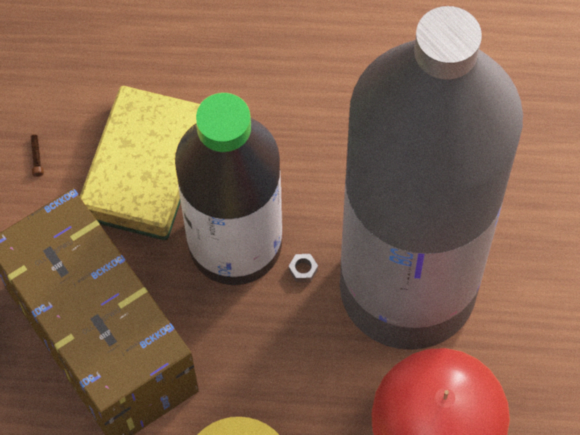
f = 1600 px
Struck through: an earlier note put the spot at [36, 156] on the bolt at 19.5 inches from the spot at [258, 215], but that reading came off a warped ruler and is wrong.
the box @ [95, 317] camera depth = 36.8 inches.
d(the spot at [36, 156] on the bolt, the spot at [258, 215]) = 7.6 inches.
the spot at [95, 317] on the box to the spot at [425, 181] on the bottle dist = 9.6 inches.
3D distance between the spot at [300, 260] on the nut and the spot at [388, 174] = 9.4 inches.
